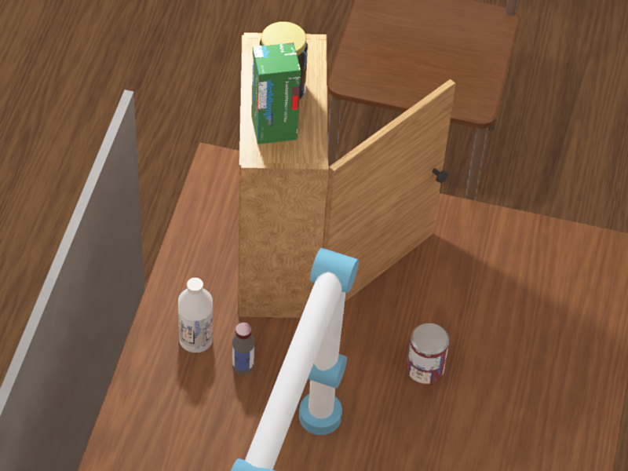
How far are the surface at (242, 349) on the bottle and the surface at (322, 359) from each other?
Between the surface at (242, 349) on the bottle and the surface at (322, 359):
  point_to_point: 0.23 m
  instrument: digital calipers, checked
0.23 m.
